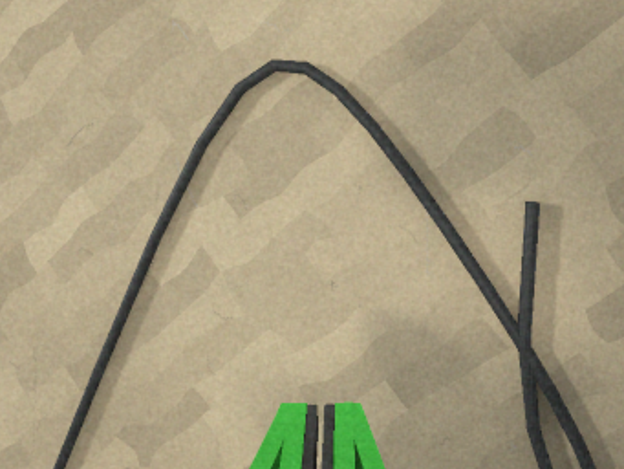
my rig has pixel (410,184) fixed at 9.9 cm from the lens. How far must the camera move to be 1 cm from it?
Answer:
8.9 cm
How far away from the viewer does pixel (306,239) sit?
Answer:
11 cm
